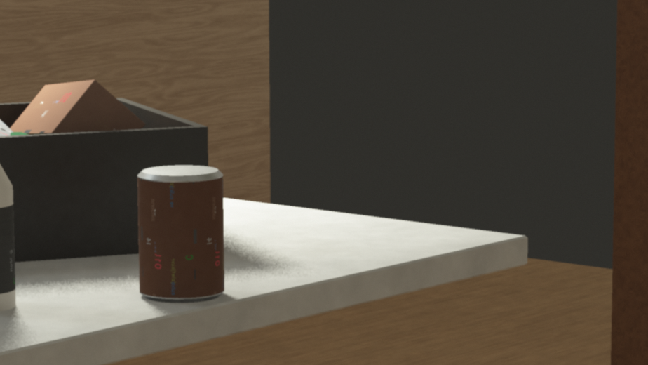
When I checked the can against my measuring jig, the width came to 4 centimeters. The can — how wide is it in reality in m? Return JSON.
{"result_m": 0.04}

